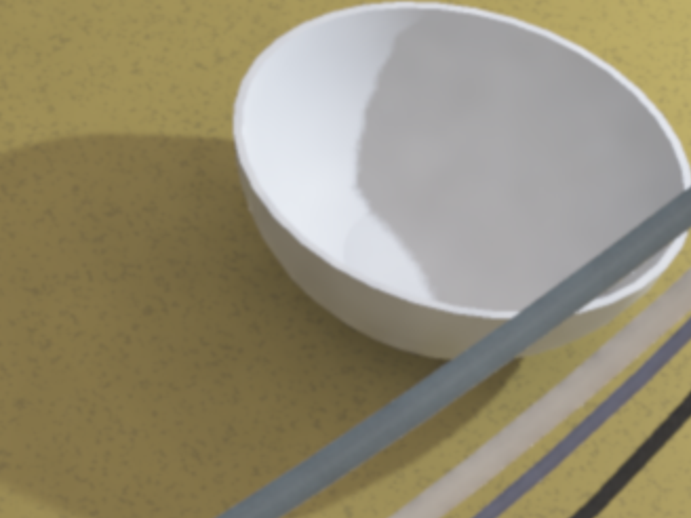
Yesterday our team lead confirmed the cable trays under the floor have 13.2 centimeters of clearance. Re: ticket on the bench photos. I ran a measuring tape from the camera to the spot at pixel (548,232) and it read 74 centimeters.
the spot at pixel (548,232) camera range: 74 centimeters
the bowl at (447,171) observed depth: 75.1 centimeters
